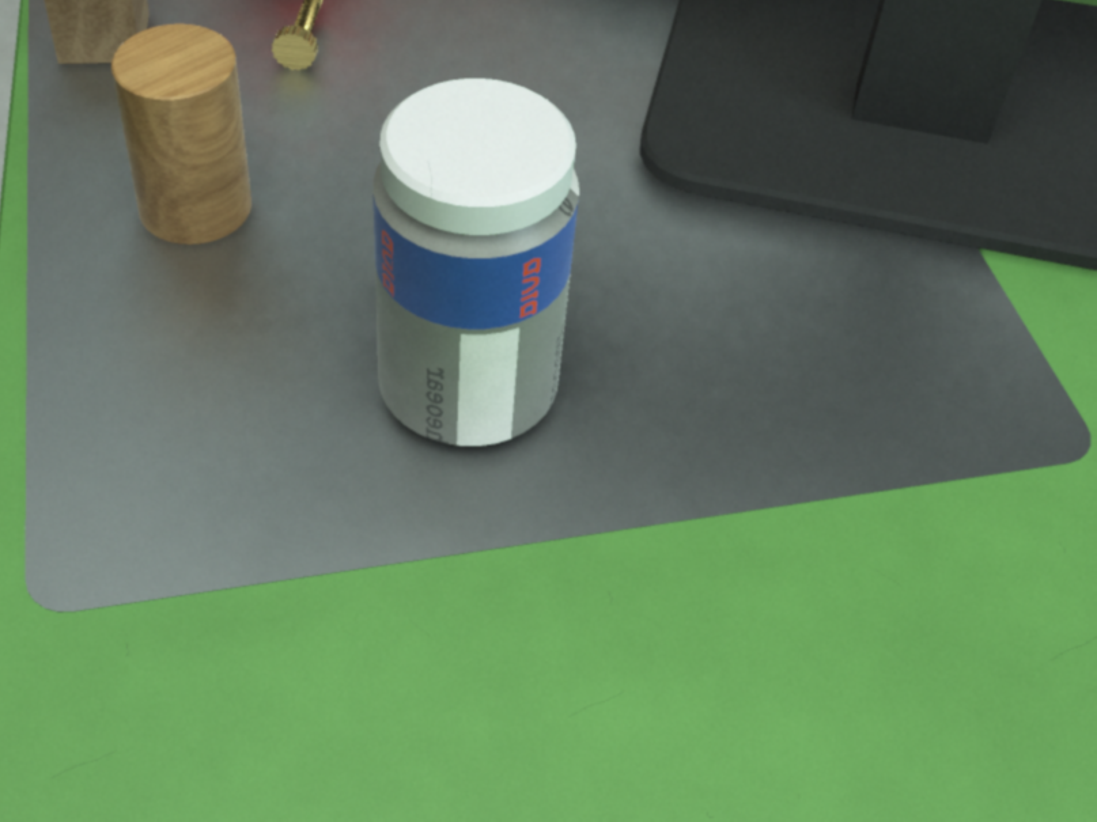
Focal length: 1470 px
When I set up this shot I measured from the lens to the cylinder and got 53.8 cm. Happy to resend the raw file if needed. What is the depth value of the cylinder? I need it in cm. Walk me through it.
Distance = 53.8 cm (as stated)
So the depth is 53.8 cm.
